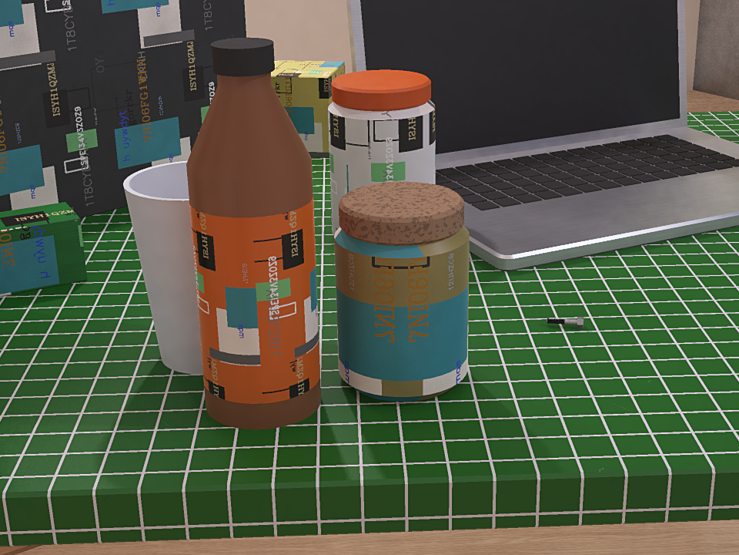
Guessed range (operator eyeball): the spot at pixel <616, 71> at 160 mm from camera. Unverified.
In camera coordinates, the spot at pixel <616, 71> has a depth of 1067 mm.
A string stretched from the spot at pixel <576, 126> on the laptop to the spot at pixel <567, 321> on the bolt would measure 392 mm.
